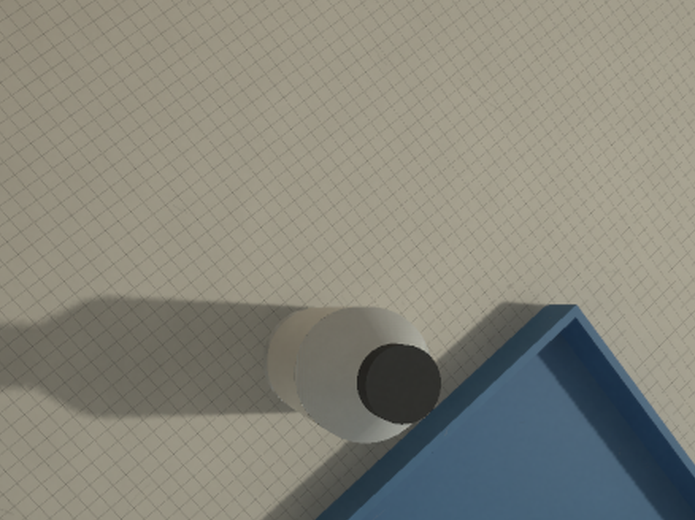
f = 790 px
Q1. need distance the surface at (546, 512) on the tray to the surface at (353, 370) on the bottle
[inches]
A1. 9.1

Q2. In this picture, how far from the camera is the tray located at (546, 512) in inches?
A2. 18.8

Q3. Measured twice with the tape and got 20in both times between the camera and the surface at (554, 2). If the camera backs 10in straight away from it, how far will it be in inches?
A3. 30

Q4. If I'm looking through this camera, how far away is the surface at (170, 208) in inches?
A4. 17.4

